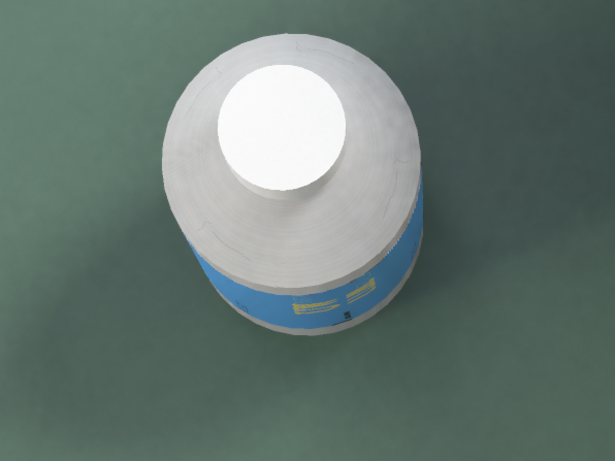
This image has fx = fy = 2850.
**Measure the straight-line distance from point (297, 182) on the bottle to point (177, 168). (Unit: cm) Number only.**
4.8

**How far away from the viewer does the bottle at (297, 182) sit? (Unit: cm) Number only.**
66.4

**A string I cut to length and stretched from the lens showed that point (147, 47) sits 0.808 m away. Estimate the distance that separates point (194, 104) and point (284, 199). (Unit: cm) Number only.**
4.1

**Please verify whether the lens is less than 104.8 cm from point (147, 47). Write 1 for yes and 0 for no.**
1

